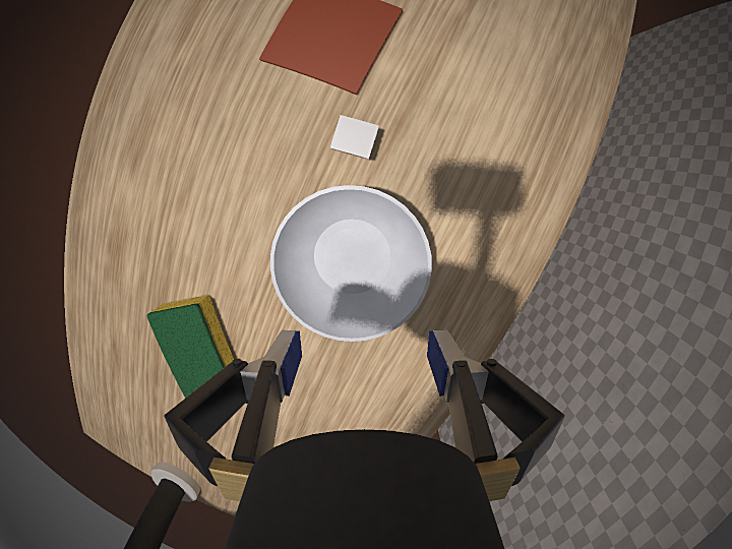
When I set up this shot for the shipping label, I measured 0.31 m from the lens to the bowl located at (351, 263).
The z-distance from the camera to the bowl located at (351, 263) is 0.31 m.
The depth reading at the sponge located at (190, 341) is 0.31 m.
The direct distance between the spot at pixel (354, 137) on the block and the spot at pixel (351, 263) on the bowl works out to 0.12 m.
